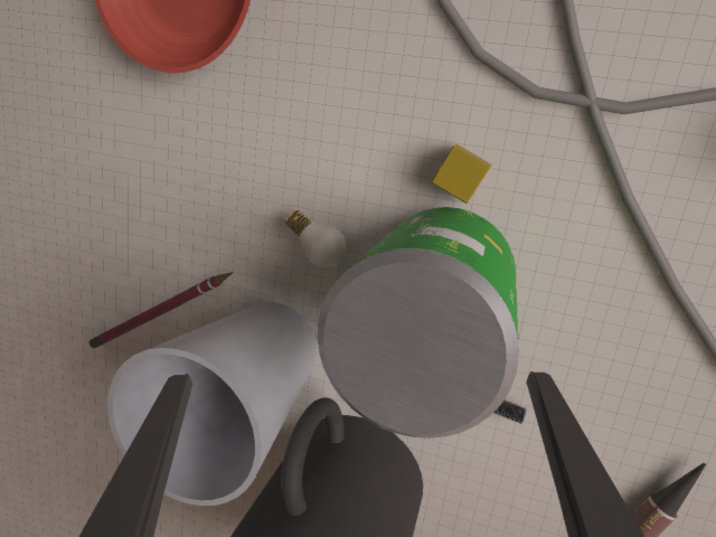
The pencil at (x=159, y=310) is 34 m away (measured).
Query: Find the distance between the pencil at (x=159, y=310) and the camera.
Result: That 34 m doesn't fit this picture. I'd estimate 33.7 cm.
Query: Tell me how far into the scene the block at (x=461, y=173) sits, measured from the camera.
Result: 24.7 cm
